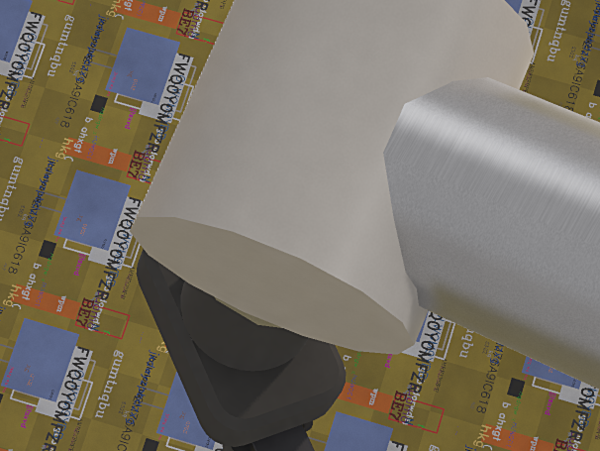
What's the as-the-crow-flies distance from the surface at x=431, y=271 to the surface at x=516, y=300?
1.1 in
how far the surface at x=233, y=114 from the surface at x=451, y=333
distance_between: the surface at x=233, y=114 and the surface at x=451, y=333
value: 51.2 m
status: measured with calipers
That 51.2 m doesn't fit this picture. I'd estimate 51.2 in.
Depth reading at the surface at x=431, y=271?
23.8 in
